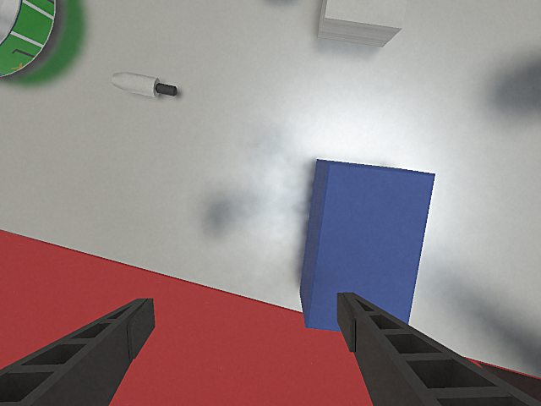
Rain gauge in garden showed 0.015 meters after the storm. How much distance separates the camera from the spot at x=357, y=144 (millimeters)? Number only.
209
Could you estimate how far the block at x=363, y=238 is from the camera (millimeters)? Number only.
170
